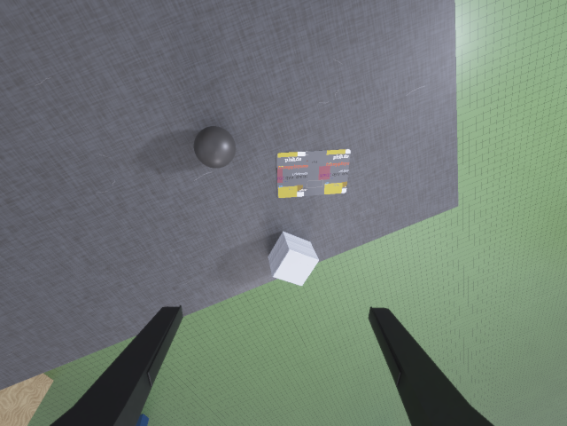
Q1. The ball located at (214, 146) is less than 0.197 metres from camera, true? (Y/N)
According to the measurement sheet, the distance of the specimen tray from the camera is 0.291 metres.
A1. N

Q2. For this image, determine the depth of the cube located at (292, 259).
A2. 0.306 metres

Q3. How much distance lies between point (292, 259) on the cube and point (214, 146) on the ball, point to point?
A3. 0.151 metres

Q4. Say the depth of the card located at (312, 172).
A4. 0.307 metres

